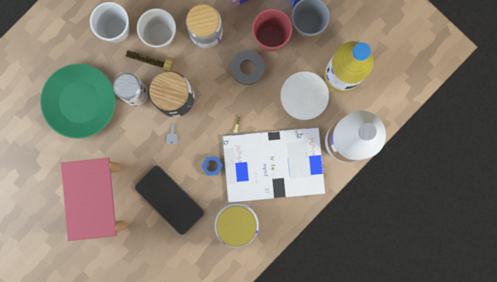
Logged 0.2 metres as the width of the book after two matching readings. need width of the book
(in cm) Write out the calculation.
Real size ~ 20.0 cm, as given
There's nothing to calculate: the width is 20.0 cm.
